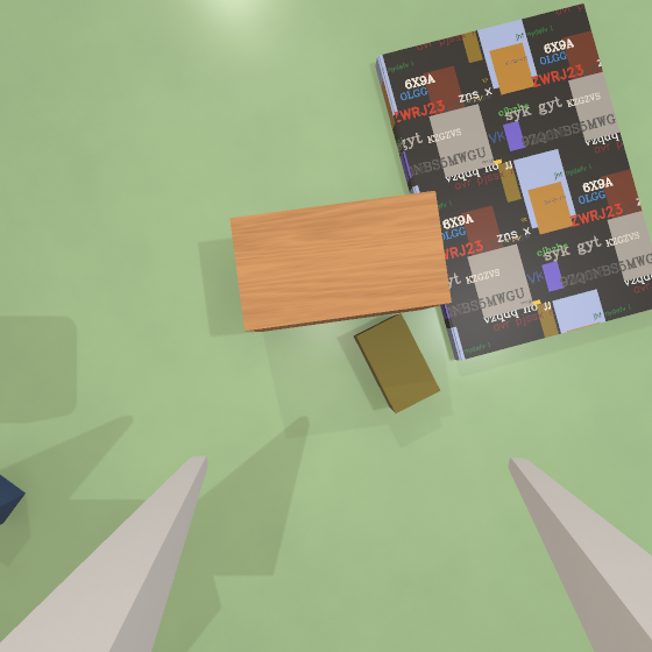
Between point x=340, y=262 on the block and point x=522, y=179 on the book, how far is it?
13.4 cm
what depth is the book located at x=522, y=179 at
24.5 cm
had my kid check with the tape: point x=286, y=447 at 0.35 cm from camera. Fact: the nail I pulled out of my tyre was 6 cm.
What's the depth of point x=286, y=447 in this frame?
Roughly 24.9 cm. The 0.35 cm figure must have the wrong number or unit.
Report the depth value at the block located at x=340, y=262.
19.5 cm
